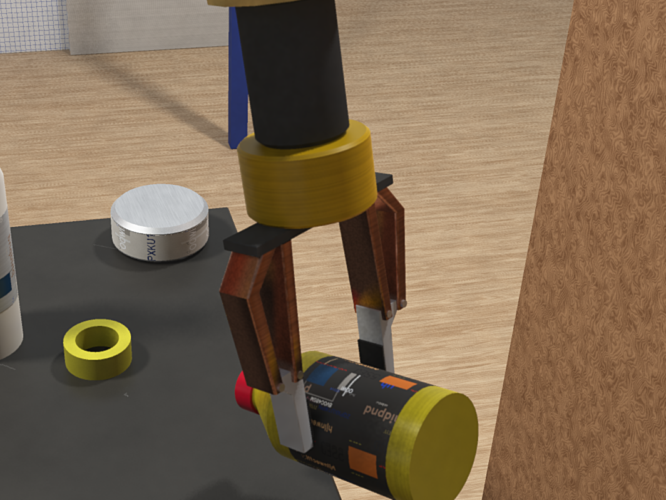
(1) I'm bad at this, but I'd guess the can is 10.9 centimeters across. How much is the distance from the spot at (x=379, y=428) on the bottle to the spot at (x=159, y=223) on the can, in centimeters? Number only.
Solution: 37.7
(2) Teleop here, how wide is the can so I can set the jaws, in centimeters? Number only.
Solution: 8.2
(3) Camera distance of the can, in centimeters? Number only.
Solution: 86.7
